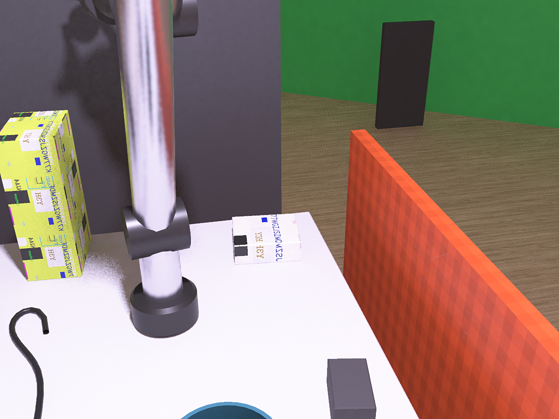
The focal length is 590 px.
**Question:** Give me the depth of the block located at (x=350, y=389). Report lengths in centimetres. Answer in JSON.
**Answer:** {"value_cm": 48.4}

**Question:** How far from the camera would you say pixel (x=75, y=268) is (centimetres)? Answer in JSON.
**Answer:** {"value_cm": 67.6}

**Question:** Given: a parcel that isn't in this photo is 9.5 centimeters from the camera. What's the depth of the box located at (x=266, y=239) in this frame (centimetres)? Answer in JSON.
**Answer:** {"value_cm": 70.2}

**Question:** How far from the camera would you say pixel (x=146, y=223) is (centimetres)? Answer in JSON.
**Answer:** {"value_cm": 53}

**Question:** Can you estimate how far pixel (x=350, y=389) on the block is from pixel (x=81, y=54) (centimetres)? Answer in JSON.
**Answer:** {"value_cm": 66.4}

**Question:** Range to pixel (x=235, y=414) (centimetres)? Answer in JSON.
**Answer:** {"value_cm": 38}

